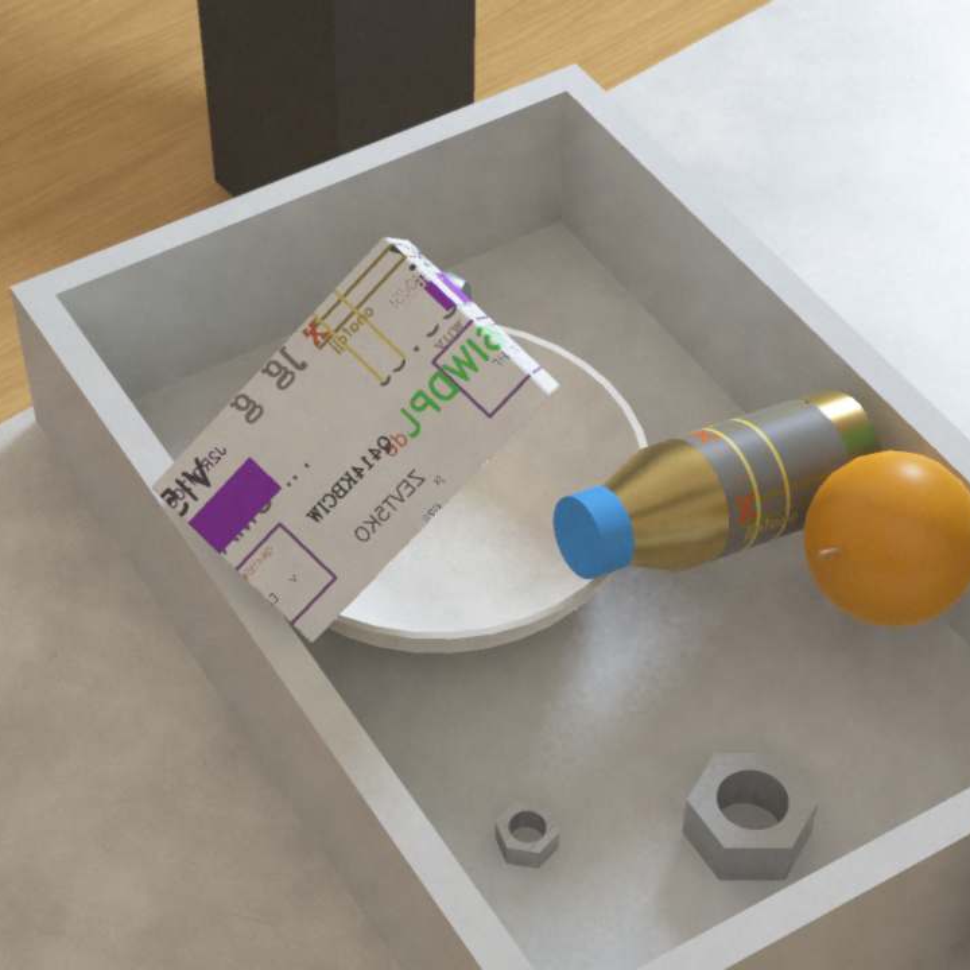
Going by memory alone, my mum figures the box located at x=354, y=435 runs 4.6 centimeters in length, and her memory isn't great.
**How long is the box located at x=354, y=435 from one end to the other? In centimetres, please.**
My estimate is 11.9 centimeters.

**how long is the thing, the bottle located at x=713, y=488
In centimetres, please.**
close to 12.3 centimeters

